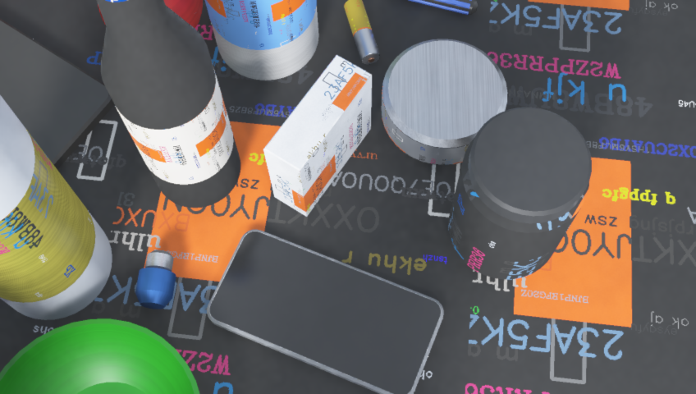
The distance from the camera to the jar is 47.7 centimeters.
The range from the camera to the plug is 55.2 centimeters.
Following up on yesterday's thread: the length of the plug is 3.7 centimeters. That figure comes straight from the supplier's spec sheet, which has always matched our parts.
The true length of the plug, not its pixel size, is 3.7 centimeters.
